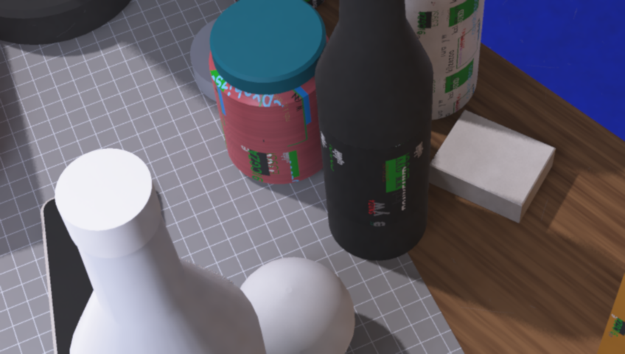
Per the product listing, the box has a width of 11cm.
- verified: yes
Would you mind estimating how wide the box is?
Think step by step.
True size = 11.0 cm (given)
Answer: 11.0 cm
